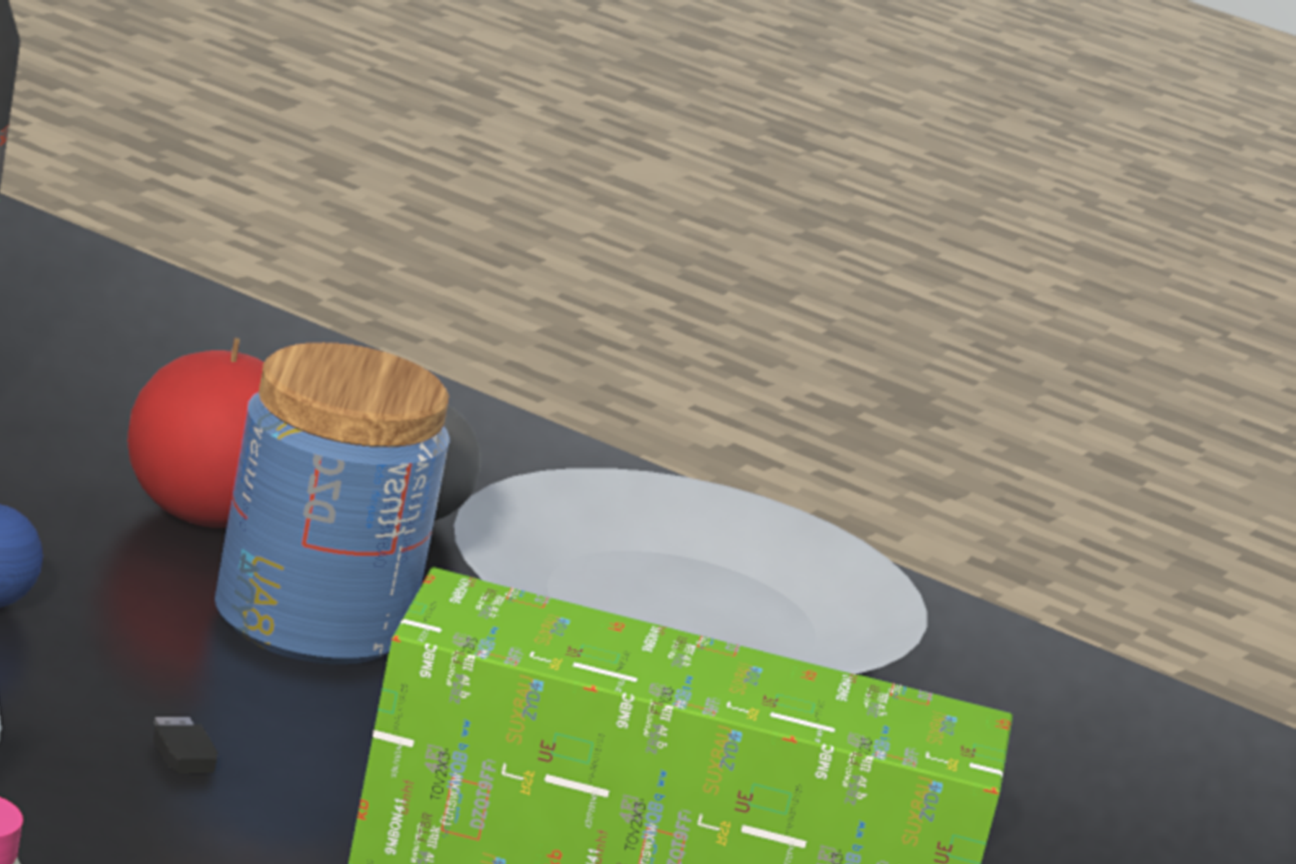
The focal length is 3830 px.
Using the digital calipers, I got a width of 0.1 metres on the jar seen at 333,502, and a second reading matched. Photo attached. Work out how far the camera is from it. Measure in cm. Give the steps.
Physical span ~ 10.0 cm (from the question)
Endpoints: (235, 487), (433, 521)
Span in the image = sqrt((433 - 235)**2 + (521 - 487)**2) = 201 px
Depth = focal length * physical span / span in the image = 3830 * 10.0 / 201 = 190.5 cm
